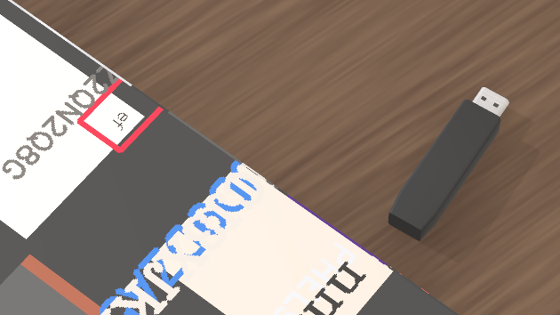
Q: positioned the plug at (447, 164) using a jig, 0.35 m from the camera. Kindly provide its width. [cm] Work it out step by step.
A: Depth = 35.0 cm (given)
Edges: (429, 149), (468, 175)
Size in pixels = sqrt((468 - 429)^2 + (175 - 149)^2) = 47 px
Focal length ≈ 1900 px
True size = depth * size in pixels / focal length = 35.0 * 47 / 1900 = 0.9 cm
